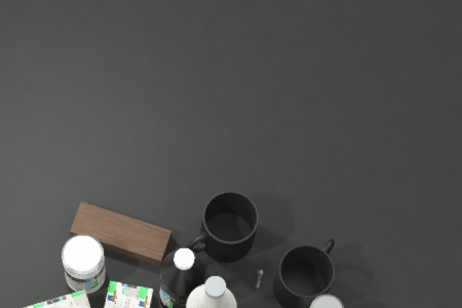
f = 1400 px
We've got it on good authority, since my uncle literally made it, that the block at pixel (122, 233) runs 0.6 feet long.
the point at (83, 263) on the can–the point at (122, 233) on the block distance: 0.5 feet
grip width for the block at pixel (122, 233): 0.2 feet
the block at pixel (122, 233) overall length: 0.6 feet
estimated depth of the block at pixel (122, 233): 8.6 feet
